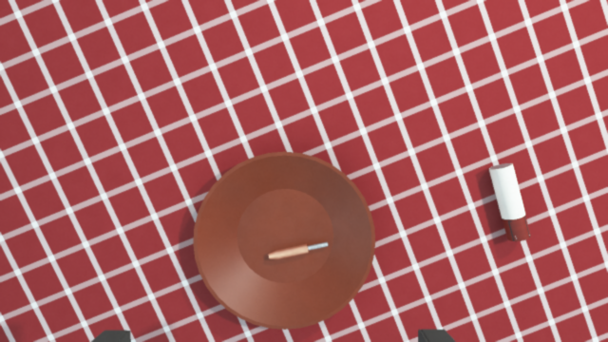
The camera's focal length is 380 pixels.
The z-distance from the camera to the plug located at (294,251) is 324 millimeters.
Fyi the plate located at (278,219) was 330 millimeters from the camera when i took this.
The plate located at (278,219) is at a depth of 330 millimeters.
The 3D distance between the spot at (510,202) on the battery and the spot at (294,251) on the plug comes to 186 millimeters.
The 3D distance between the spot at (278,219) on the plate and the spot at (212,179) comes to 67 millimeters.
